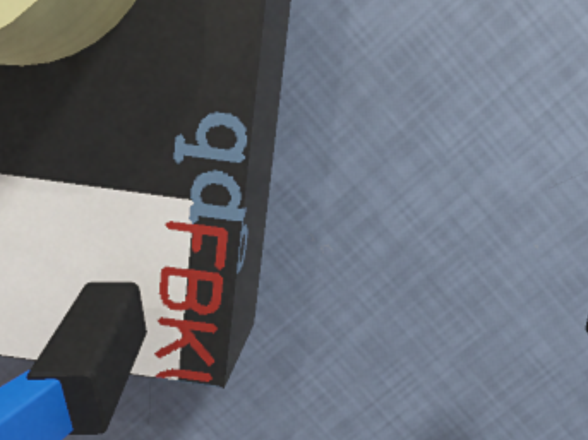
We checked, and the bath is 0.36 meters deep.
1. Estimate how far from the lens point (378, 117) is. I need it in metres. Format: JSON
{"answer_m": 0.135}
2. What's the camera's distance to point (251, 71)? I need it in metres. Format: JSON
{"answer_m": 0.102}
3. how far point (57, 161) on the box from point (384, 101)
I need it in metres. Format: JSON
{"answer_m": 0.074}
